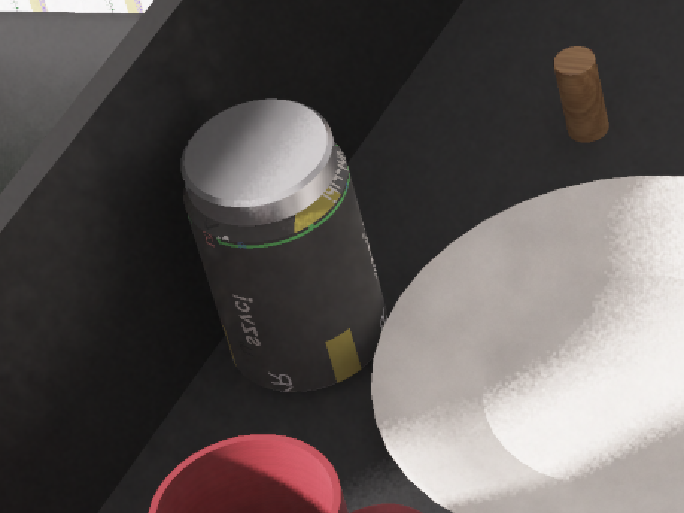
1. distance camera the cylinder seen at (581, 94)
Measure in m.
Estimated at 1.76 metres.
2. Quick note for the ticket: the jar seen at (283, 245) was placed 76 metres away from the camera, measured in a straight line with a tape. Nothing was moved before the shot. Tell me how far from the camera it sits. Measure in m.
About 1.63 metres, going by the photo. Is 76 metres a typo?
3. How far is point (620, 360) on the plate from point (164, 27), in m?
It comes to 0.25 metres.
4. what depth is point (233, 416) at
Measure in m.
Its depth is about 1.7 metres.
